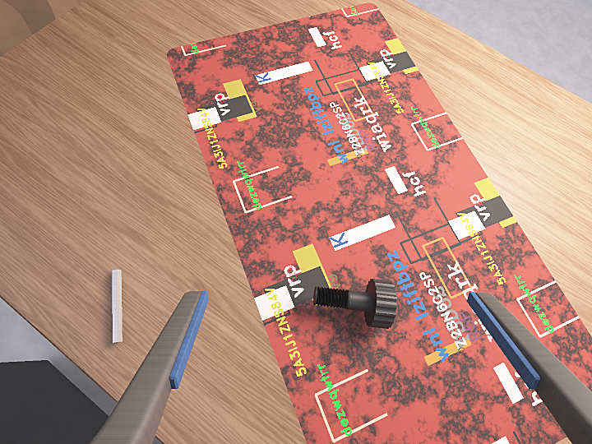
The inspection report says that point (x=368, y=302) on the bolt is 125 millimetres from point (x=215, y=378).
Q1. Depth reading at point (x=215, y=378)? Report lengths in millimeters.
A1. 248 millimetres

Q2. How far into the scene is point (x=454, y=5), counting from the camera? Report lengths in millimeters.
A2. 1281 millimetres

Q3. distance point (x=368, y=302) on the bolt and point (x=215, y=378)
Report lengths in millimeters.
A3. 125 millimetres

